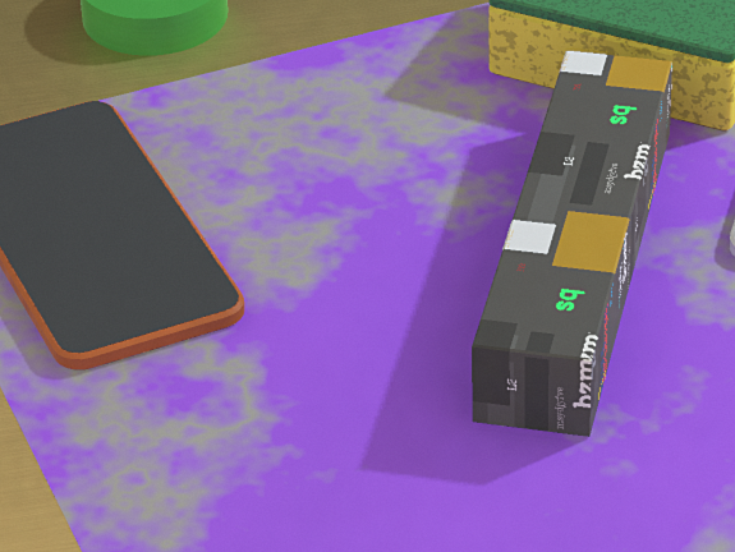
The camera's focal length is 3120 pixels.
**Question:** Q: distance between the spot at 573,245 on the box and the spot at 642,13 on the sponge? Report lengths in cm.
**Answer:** 15.7

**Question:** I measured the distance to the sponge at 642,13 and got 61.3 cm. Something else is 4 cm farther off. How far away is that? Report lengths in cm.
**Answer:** 65.3

